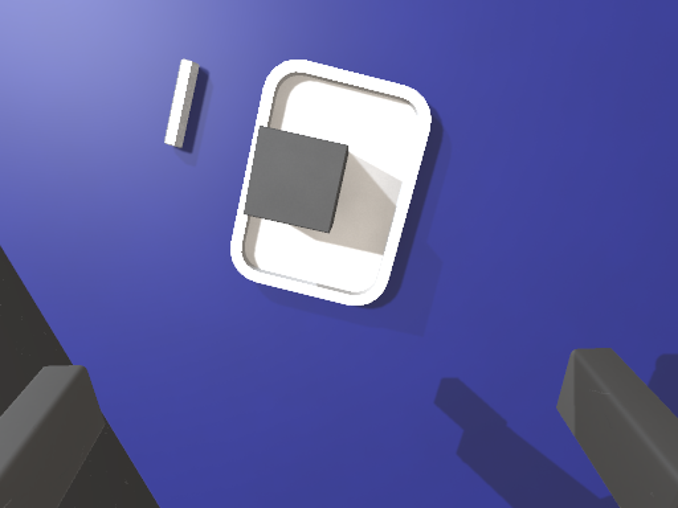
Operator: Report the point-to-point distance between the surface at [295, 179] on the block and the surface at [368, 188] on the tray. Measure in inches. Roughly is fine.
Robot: 2 inches
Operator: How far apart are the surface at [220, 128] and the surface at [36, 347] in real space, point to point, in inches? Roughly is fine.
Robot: 24 inches
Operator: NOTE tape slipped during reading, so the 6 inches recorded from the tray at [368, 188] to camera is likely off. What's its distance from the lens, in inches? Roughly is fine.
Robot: 9 inches
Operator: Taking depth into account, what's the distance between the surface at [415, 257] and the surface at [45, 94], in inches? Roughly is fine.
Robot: 8 inches
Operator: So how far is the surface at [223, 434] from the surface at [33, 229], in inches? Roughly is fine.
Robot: 6 inches
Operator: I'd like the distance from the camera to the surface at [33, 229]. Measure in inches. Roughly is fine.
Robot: 9 inches
